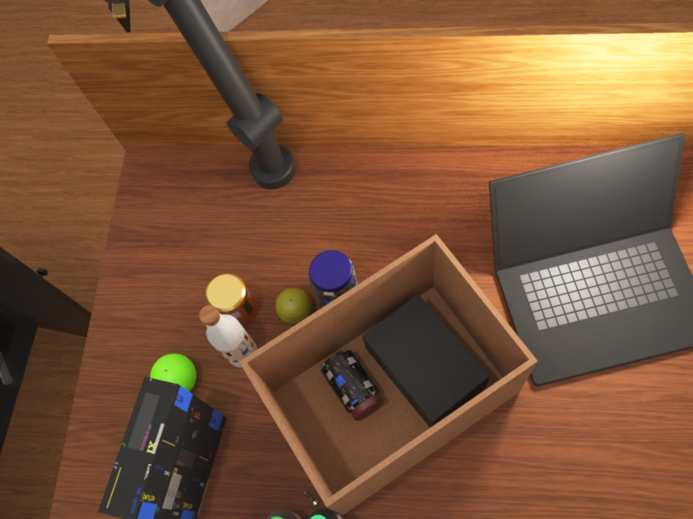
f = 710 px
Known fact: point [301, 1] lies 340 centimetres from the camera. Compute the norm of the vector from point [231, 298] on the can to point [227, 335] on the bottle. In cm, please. 12.9 centimetres
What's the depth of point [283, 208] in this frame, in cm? 186.5 centimetres
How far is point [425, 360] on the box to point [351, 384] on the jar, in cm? 17.3 centimetres
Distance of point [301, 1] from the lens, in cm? 340 centimetres
